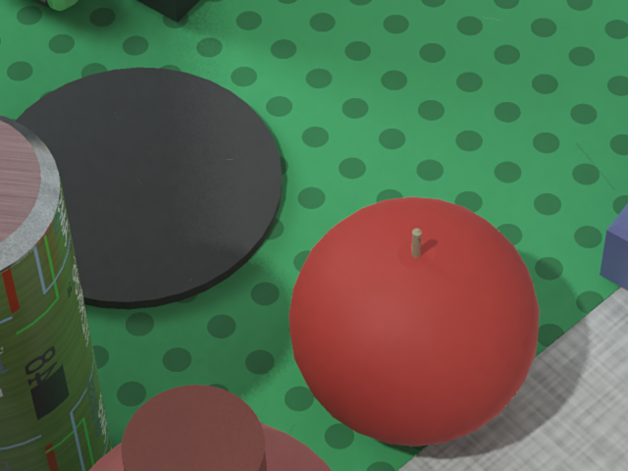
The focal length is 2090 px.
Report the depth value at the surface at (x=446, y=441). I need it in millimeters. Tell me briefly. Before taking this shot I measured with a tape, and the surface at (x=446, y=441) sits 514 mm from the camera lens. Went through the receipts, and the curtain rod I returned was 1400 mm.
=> No need to estimate: it's 514 mm.
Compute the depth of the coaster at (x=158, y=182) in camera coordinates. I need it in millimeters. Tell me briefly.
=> That's 582 mm.
